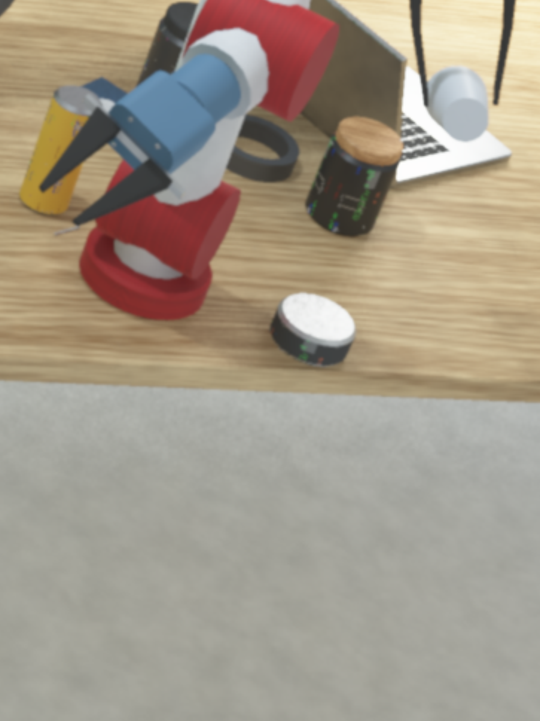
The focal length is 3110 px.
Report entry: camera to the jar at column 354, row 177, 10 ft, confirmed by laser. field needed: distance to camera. 10 ft
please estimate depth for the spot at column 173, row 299 Roughly 9.3 ft
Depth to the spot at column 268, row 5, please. Roughly 8.5 ft
